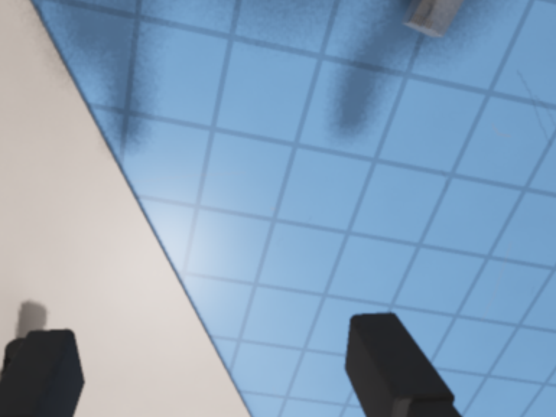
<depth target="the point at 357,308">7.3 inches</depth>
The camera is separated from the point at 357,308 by 7.3 inches.
